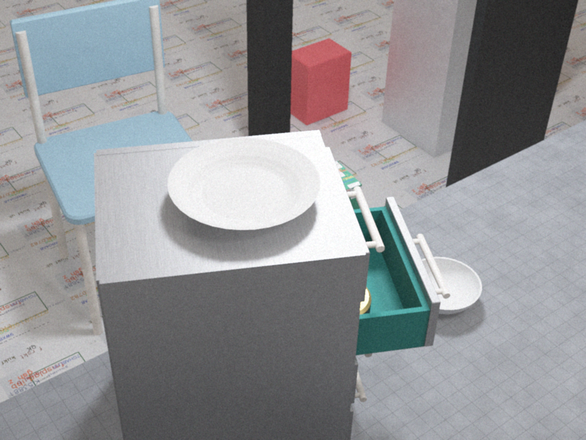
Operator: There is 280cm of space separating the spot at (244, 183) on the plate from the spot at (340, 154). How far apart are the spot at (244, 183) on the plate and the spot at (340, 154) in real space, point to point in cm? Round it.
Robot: 280cm
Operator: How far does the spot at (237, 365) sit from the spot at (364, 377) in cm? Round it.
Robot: 46cm
